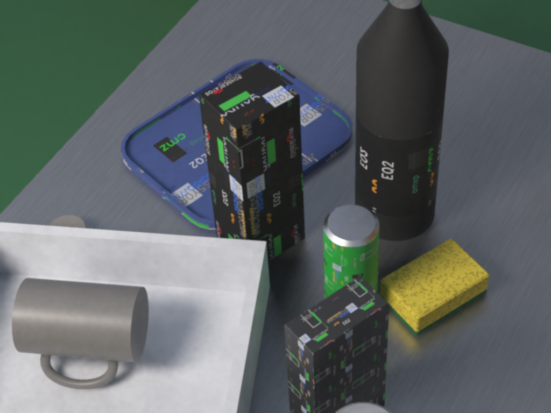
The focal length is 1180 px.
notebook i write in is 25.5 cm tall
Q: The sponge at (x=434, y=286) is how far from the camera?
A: approx. 118.9 cm
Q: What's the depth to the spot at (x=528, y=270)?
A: approx. 123.7 cm
